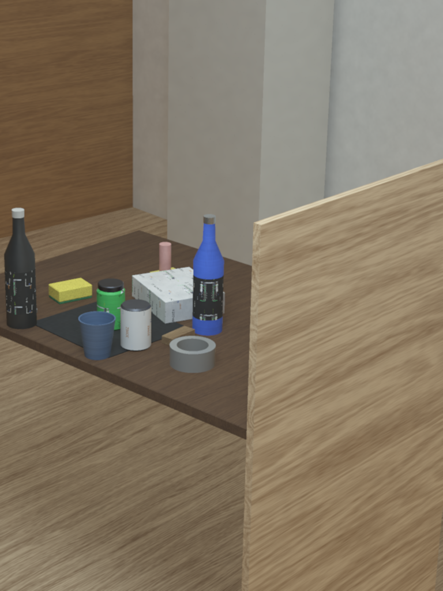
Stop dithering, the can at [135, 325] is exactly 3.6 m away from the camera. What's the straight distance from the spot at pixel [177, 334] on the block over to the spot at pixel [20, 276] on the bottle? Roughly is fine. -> 0.5 m.
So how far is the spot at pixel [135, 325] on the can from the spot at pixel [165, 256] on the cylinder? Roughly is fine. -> 0.5 m.
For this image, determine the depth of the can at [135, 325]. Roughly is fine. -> 3.6 m.
